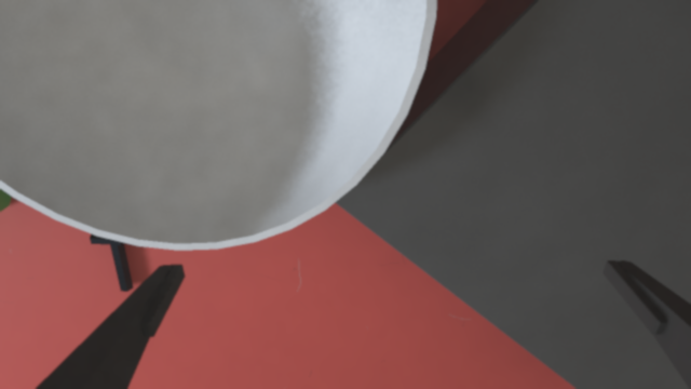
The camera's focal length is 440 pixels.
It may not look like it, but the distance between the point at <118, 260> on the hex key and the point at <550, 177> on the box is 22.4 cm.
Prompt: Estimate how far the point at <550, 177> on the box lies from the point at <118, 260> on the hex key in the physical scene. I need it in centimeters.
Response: No need to estimate: it's 22.4 cm.

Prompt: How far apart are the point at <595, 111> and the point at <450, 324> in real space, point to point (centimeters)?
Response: I get 16.1 cm.

